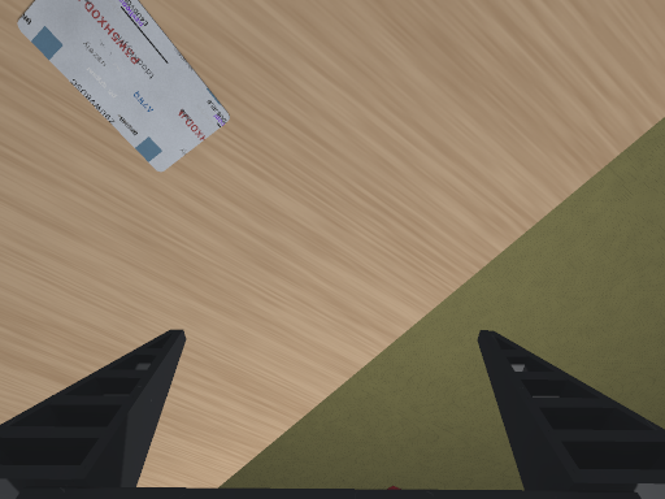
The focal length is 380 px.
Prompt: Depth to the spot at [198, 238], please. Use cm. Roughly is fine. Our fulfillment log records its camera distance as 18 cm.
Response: 18

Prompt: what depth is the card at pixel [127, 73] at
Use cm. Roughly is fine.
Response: 14

